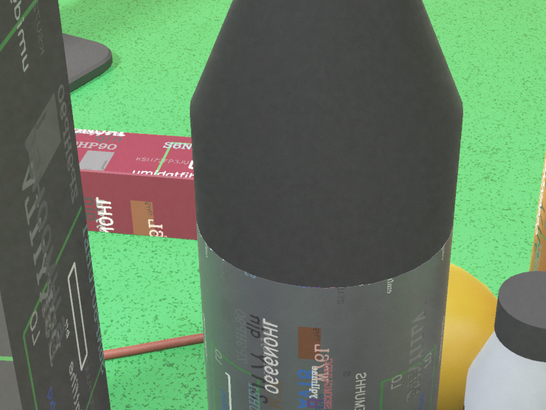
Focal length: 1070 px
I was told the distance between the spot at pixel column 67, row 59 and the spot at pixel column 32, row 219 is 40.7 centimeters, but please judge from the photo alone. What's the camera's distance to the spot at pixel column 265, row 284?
About 29.1 centimeters.
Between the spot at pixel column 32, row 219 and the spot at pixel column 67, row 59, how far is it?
About 54.9 centimeters.
